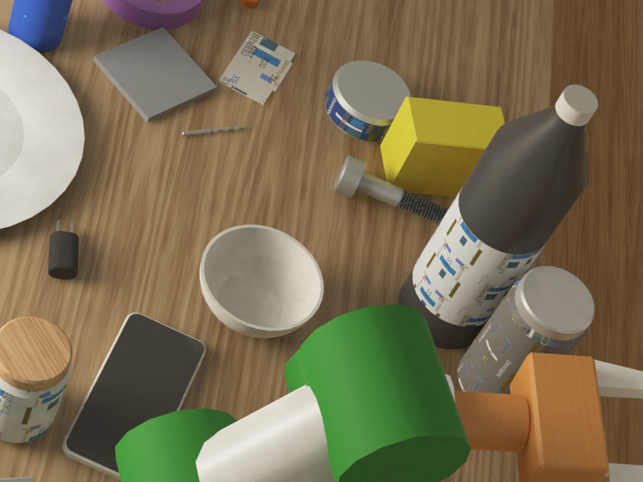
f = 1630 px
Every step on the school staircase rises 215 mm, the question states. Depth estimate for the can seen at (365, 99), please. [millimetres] 1625
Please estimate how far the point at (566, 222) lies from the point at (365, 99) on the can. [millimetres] 541
